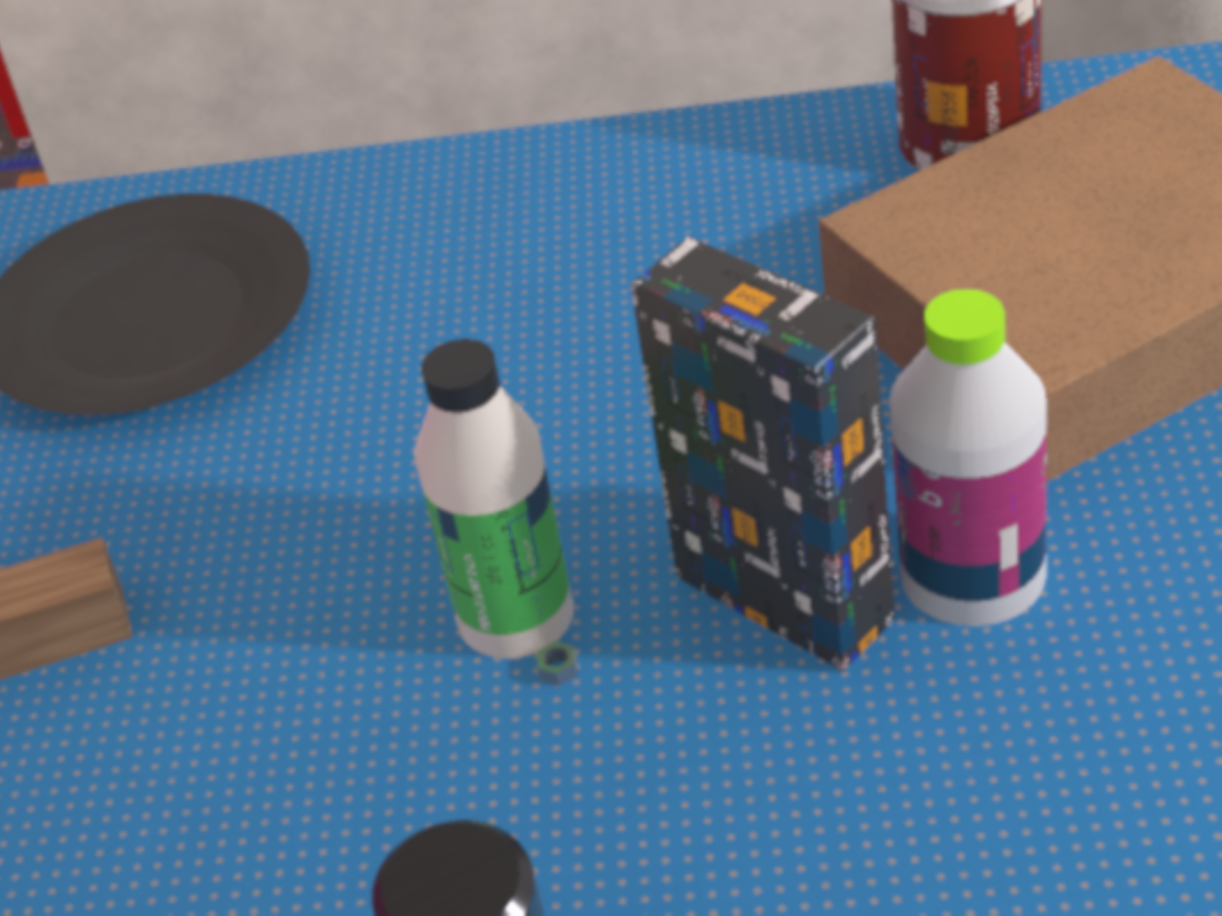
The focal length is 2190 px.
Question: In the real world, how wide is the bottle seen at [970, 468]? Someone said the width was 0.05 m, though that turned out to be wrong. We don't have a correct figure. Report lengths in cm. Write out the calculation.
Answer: Depth ≈ 87.6 cm
Opposite edges: (894, 458), (1043, 458)
Span in the image = 1043 − 894 = 149 px
Physical span = depth × span in the image / focal length = 87.6 × 149 / 2190 = 6.0 cm
